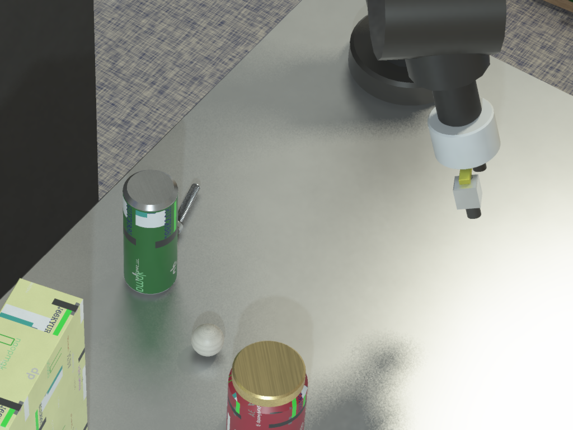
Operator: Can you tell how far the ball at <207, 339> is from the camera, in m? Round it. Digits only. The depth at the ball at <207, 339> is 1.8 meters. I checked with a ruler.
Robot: 1.8
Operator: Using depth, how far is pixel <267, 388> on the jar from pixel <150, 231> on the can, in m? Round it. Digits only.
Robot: 0.2
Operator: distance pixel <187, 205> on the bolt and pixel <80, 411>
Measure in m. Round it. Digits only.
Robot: 0.3
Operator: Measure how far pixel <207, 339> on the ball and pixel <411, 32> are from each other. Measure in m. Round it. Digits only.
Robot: 0.3
